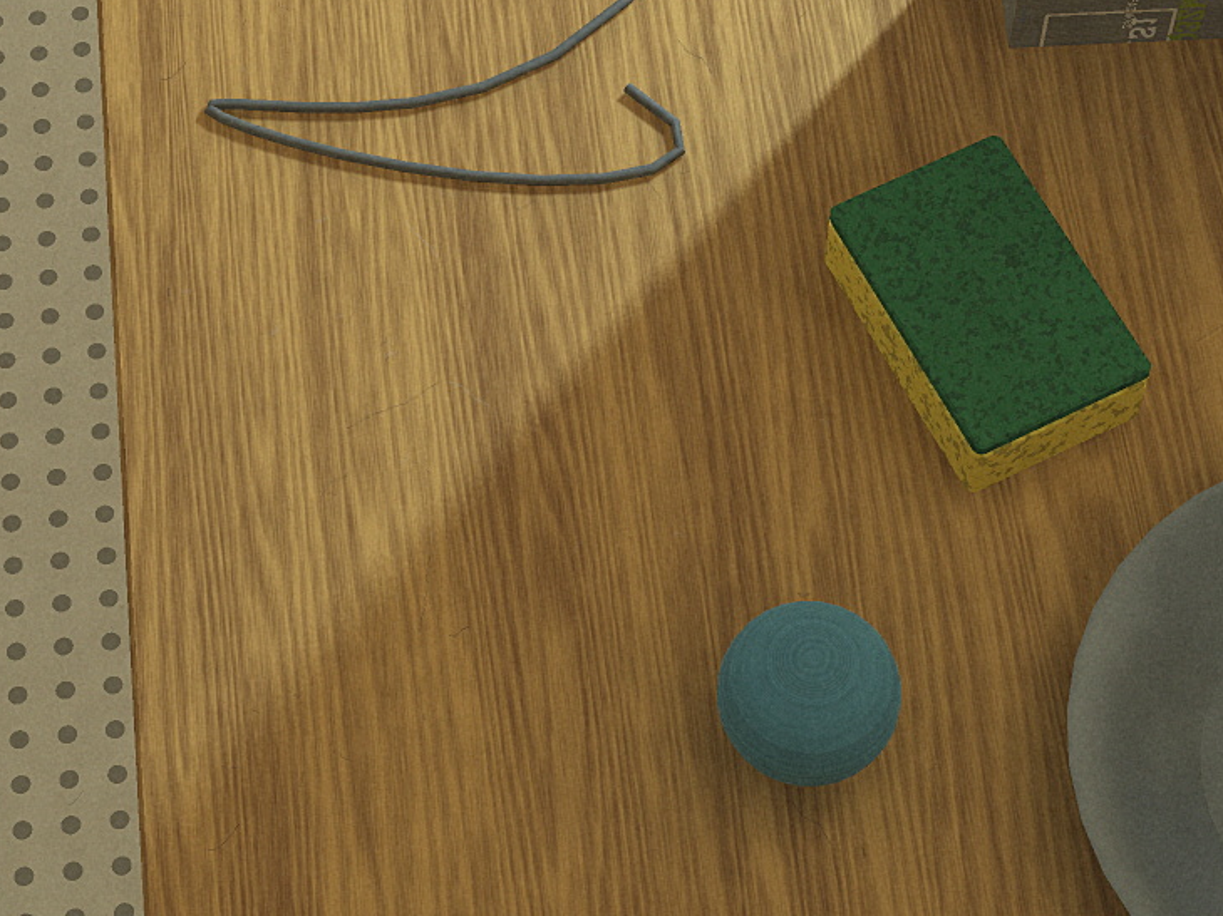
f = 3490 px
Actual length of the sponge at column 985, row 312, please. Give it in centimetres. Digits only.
10.5
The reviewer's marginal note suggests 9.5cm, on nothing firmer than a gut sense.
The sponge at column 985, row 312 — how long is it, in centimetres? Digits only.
10.5
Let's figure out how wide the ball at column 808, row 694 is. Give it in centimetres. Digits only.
5.5
